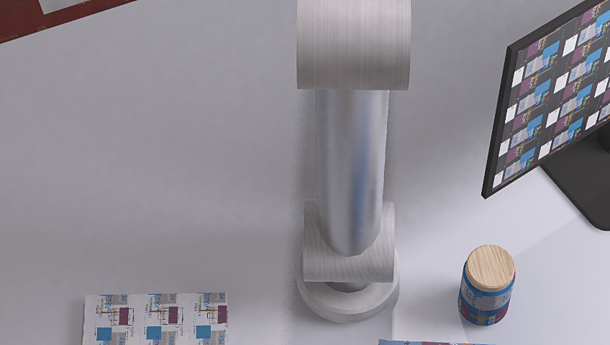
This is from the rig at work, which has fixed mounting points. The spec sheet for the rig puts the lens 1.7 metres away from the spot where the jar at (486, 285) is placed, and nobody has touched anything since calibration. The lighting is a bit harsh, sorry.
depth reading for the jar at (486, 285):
1.7 metres
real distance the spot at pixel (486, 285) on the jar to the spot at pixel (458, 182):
0.22 metres
